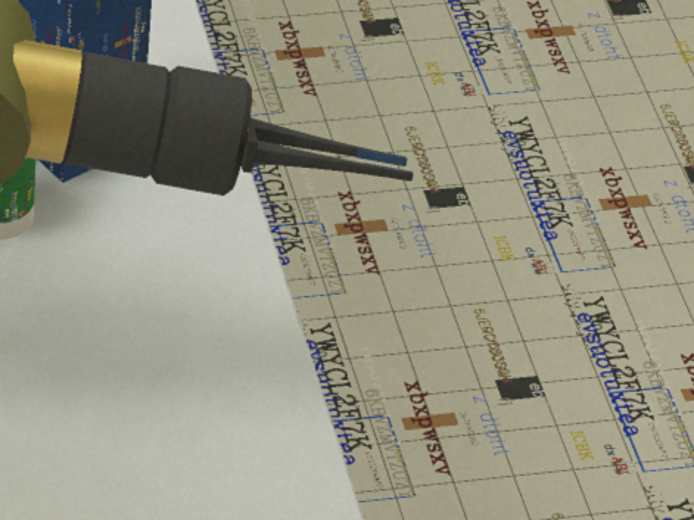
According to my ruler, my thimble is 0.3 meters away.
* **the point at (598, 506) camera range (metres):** 3.3
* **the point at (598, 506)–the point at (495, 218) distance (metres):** 0.4
